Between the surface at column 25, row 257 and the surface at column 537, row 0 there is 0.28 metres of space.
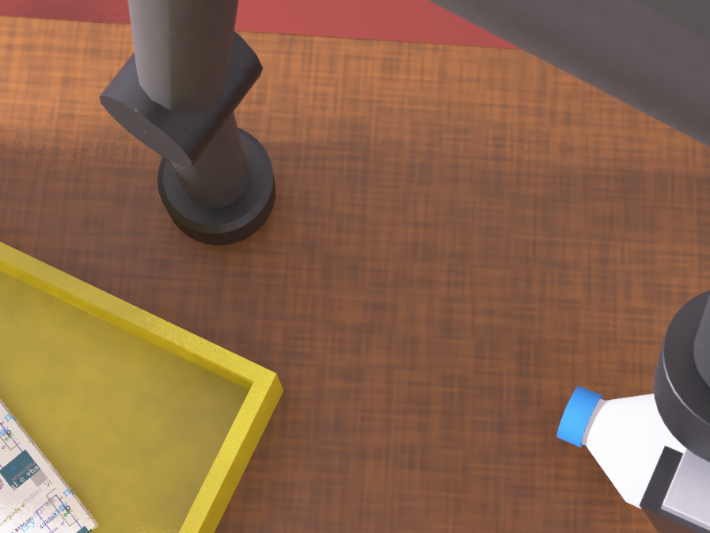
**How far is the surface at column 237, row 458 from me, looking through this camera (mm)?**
403 millimetres

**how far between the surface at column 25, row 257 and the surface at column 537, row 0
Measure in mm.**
280 millimetres

